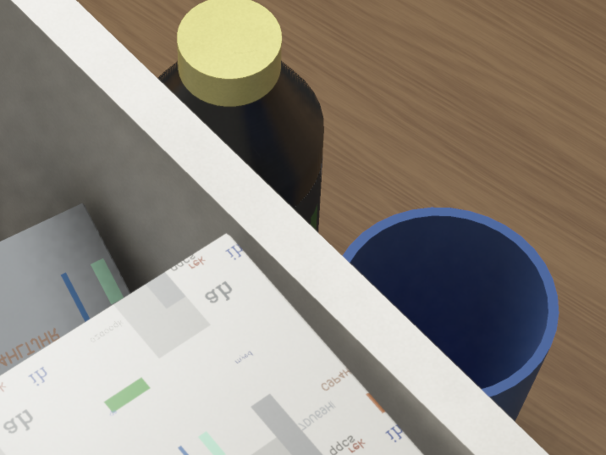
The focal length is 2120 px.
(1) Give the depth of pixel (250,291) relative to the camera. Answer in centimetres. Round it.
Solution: 52
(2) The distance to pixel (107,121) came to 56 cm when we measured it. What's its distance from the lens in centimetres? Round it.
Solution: 56
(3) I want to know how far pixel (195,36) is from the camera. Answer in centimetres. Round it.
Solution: 60
